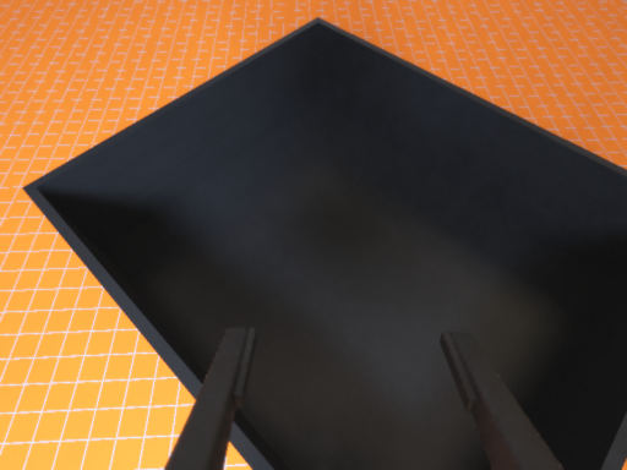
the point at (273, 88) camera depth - 30 centimeters
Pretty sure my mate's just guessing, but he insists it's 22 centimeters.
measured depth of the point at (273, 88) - 30 centimeters
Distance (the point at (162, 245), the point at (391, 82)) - 21 centimeters
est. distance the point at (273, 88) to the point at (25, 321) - 25 centimeters
